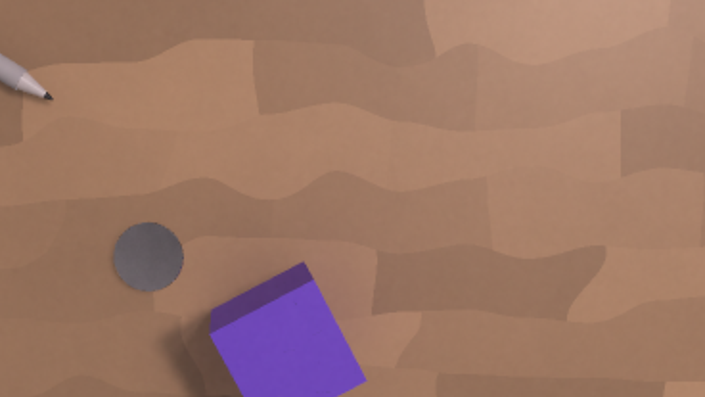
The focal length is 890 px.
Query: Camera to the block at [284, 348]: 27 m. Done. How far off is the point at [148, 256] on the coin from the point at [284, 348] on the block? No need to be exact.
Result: Around 6 cm
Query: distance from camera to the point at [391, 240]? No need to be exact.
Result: Around 30 cm
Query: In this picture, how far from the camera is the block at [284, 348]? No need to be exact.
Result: It looks closer to 27 cm, so I'd double-check that 27 m.
